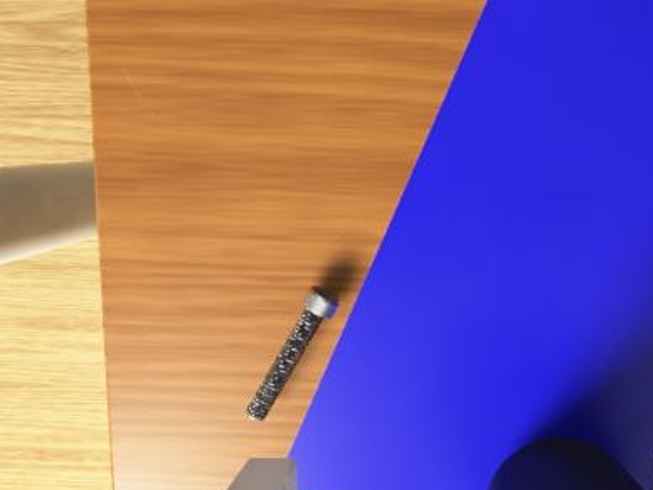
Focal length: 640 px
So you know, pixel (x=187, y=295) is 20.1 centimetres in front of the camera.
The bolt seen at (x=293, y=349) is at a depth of 19 centimetres.
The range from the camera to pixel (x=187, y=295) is 20.1 centimetres.
